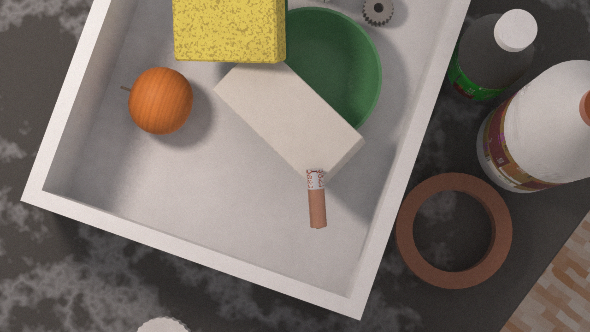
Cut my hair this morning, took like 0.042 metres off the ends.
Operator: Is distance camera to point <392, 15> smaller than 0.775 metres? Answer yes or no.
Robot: no
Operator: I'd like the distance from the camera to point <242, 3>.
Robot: 1.049 metres
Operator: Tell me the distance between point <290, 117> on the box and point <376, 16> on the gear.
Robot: 0.142 metres
